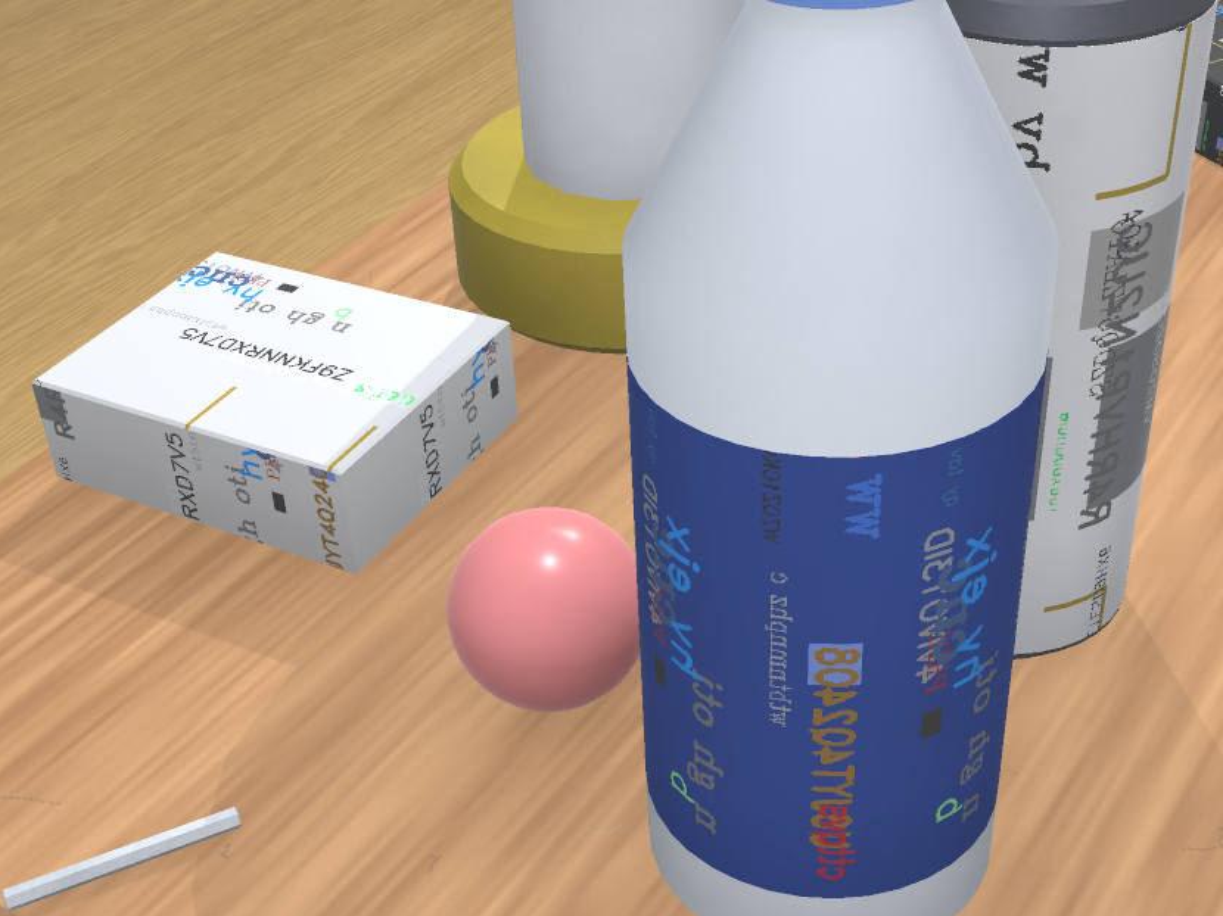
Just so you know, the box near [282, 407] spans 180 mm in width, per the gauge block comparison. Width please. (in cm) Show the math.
True span ≈ 18.0 cm (given)
Answer: 18.0 cm
